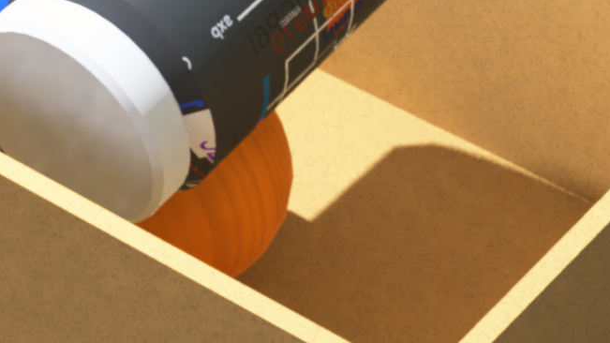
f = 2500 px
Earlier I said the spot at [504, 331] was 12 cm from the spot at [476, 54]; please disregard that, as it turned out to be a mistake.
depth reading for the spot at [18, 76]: 65 cm
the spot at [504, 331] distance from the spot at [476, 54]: 21 cm
